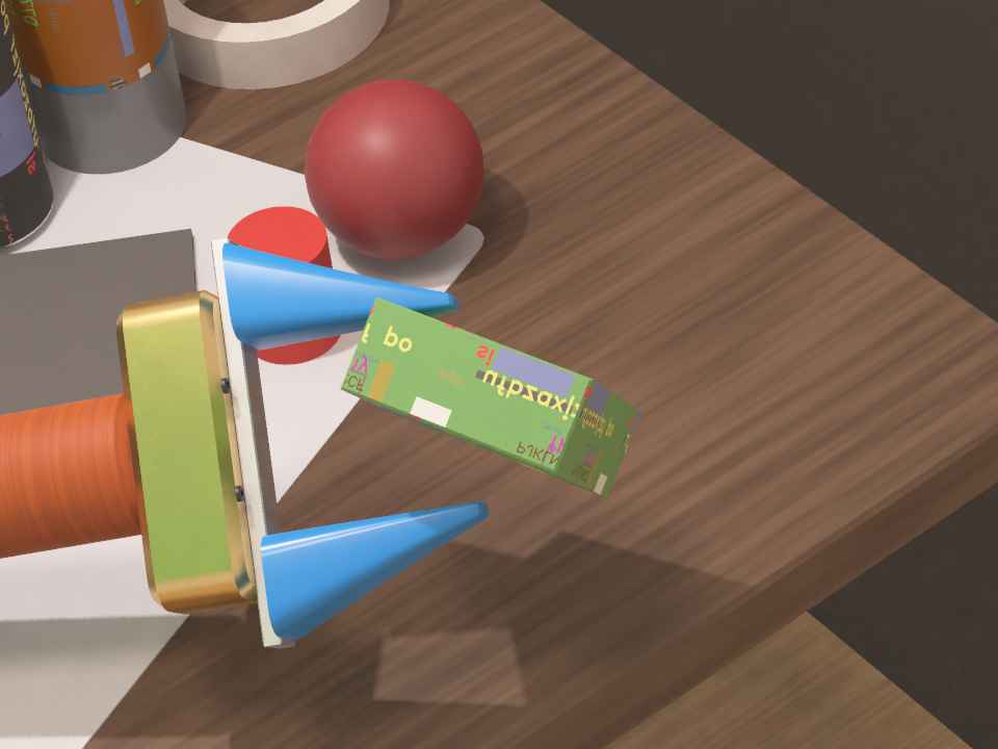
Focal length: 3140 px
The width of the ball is 6.6 centimetres.
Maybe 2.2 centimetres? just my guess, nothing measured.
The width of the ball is 6.6 centimetres.
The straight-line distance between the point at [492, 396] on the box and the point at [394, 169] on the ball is 22.5 centimetres.
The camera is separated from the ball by 113.2 centimetres.
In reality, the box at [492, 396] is 3.1 centimetres wide.
